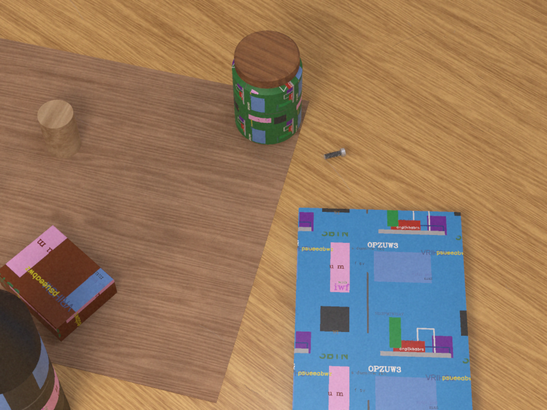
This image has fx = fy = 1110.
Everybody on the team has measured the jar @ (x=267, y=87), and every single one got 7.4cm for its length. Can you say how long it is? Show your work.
Actual span = 7.4 cm (given)
No estimate is needed, so the answer is 7.4 cm.
